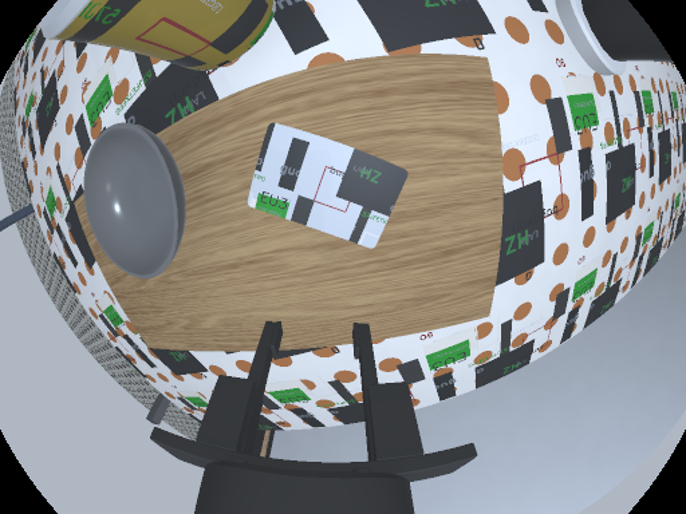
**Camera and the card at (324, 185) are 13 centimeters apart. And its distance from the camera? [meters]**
0.13m

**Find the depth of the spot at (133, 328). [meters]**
0.203m

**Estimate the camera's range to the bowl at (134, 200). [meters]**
0.129m

